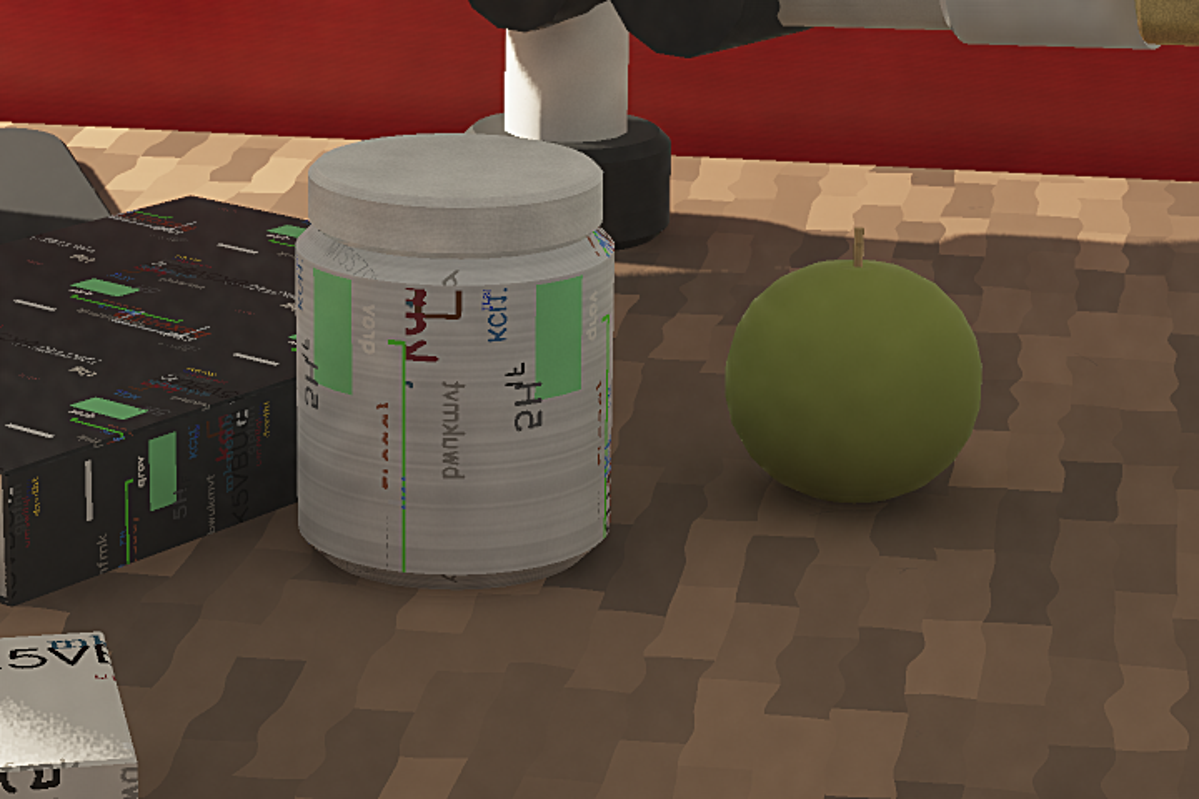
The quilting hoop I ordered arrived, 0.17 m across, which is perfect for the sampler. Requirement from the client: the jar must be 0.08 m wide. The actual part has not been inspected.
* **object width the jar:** 0.076 m
